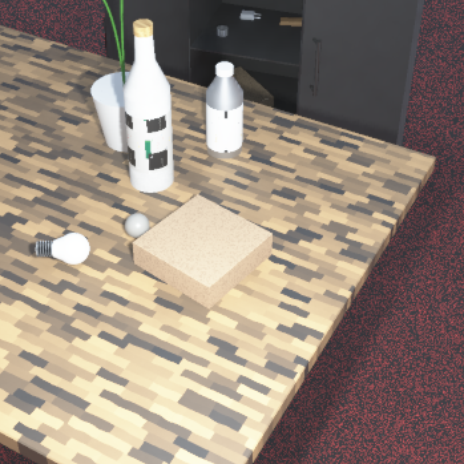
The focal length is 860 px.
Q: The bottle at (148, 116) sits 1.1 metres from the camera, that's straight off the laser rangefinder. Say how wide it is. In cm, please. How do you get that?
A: Depth = 110.0 cm (your figure)
Edge pixels: (125, 107), (170, 104)
Apparent size = sqrt((170 - 125)^2 + (107 - 104)^2) = 45 px
Actual size = depth * apparent size / focal length = 110.0 * 45 / 860 = 5.8 cm
